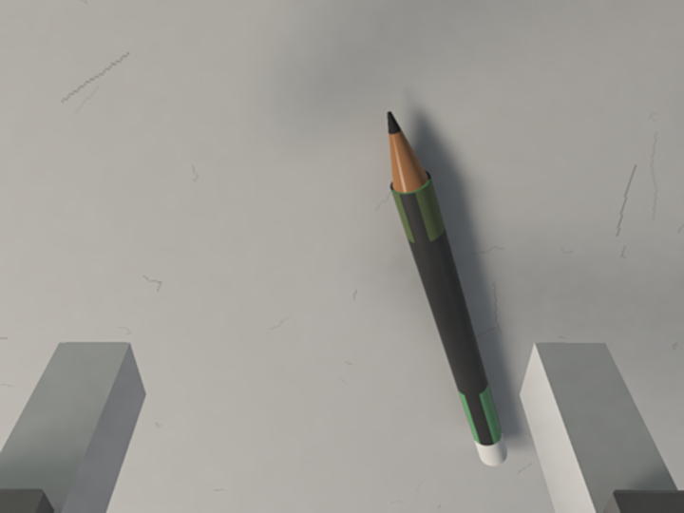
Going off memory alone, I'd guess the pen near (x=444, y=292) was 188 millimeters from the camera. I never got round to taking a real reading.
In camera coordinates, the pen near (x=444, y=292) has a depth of 146 millimeters.
